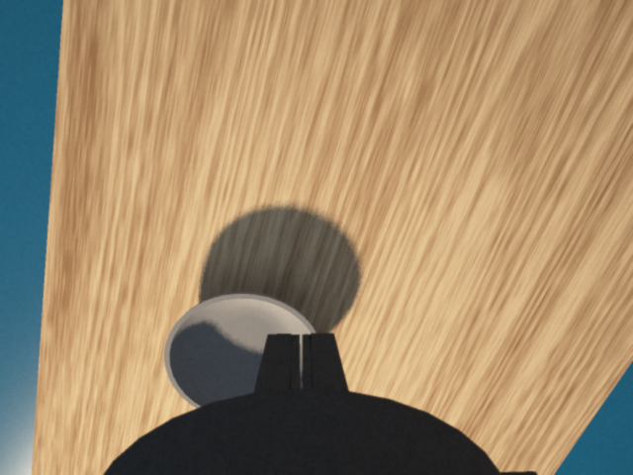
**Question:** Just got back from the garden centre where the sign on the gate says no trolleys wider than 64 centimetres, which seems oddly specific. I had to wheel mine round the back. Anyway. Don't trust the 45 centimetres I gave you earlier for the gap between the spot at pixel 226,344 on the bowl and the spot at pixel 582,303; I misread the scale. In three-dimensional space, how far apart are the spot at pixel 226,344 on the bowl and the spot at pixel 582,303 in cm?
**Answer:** 22.4

